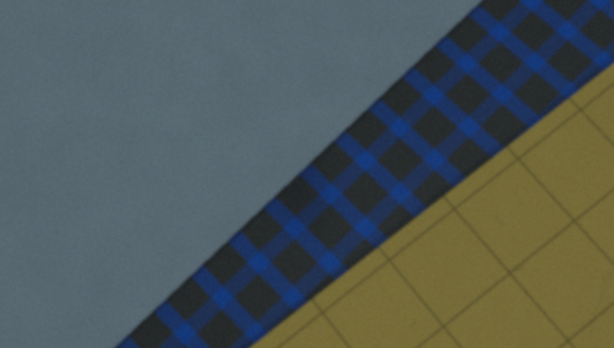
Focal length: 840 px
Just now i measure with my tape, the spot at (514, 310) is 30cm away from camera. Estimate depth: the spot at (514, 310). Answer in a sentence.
Along the camera's viewing axis, the spot at (514, 310) is 30cm out.
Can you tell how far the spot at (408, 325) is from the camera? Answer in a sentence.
The distance from the camera to the spot at (408, 325) is 30.2cm.
